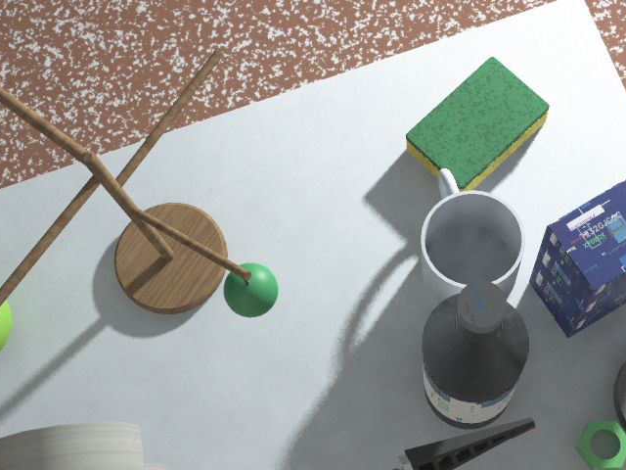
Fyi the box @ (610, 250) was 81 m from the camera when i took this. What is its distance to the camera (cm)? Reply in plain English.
About 81 centimeters, going by the photo. Is 81 m a typo?

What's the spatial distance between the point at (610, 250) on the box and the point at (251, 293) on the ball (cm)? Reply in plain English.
It's about 27 centimeters.

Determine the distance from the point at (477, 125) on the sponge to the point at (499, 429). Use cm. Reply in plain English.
38 centimeters

